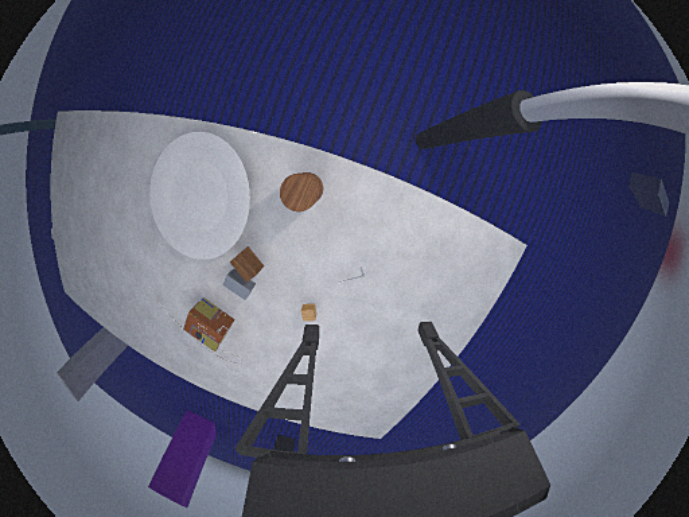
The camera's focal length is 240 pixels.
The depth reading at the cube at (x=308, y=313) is 0.484 m.
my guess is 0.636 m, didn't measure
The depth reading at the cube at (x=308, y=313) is 0.484 m.
